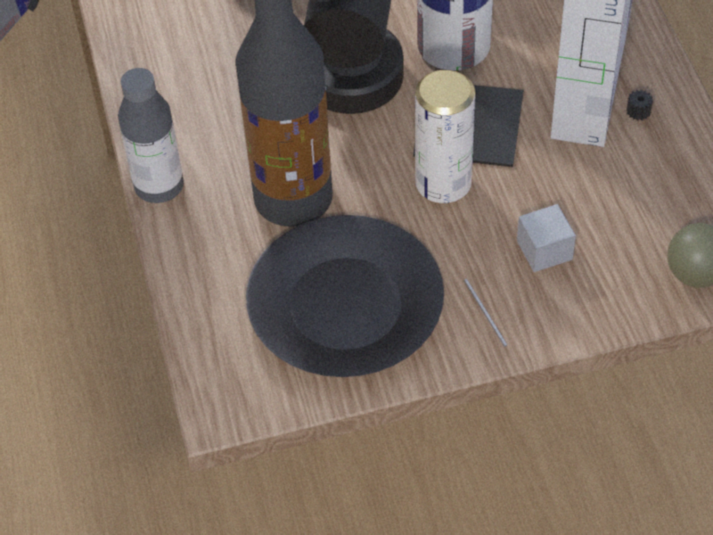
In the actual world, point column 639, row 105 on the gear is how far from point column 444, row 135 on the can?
~0.23 m
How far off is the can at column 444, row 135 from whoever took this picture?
~1.44 m
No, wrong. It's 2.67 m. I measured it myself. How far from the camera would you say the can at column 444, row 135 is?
2.67 m
